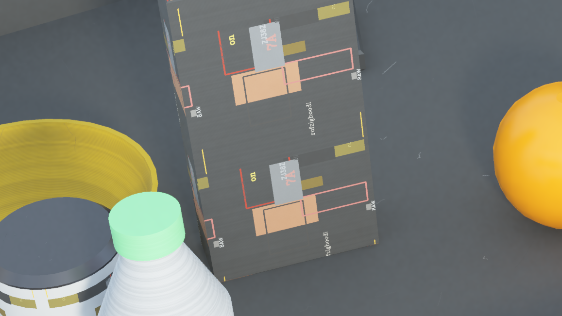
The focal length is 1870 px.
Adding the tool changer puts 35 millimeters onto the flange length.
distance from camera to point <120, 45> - 1221 millimeters
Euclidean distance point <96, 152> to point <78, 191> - 25 millimeters
